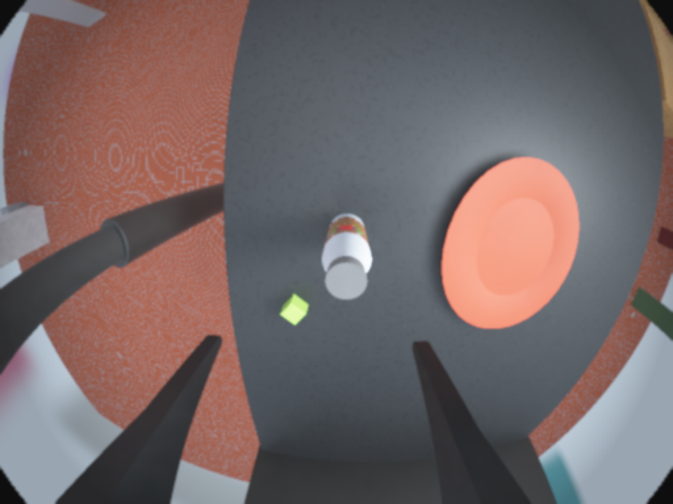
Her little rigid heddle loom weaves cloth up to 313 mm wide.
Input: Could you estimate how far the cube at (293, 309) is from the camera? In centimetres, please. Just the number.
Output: 31.2
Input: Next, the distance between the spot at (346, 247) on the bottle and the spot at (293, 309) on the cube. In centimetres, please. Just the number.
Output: 15.4
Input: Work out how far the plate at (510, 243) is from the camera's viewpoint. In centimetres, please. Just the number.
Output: 28.8
